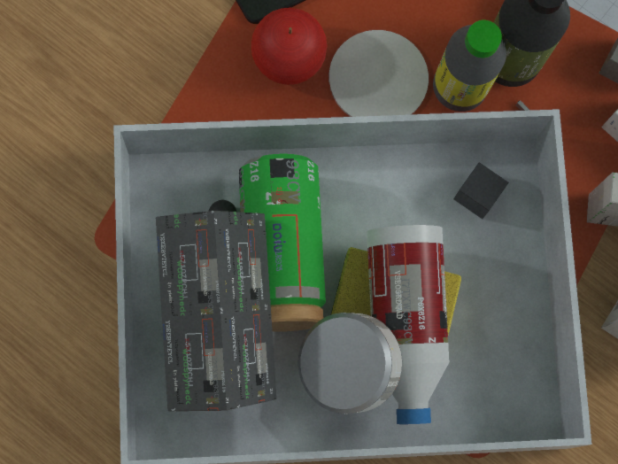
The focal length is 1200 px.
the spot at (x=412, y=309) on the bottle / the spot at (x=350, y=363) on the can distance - 7.3 centimetres
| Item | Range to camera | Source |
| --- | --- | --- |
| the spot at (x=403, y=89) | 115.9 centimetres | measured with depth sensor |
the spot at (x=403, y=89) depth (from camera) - 115.9 centimetres
